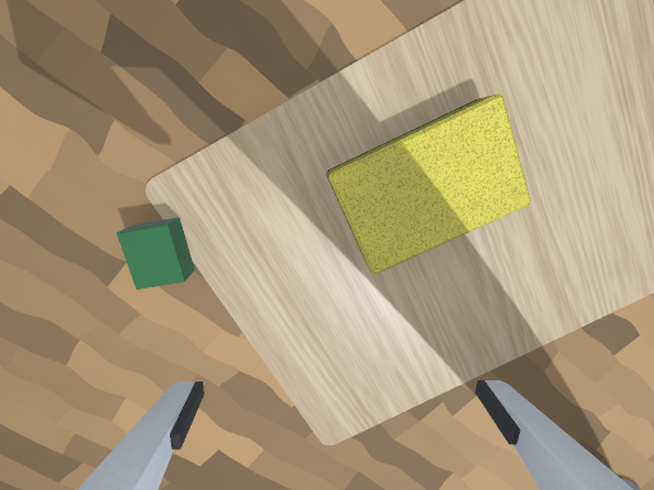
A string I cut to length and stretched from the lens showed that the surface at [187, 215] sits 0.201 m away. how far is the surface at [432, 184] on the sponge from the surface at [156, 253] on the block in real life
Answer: 0.157 m.
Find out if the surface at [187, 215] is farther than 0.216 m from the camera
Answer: Nope.
